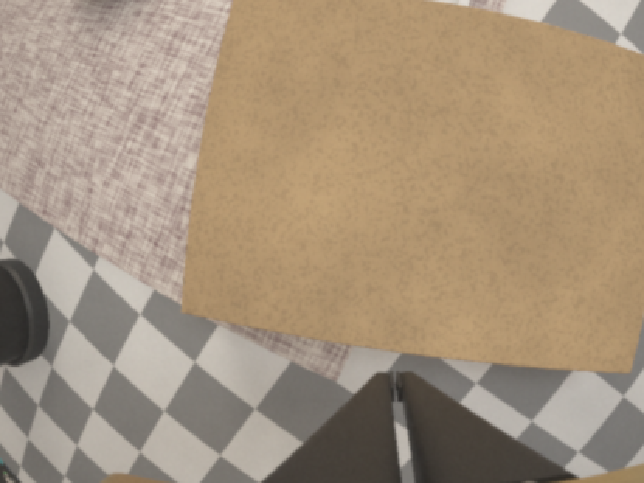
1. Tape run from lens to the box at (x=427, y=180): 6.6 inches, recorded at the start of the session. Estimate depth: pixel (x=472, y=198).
6.5 inches.
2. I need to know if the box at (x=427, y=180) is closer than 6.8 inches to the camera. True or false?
True.
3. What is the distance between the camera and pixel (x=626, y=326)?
6.1 inches.
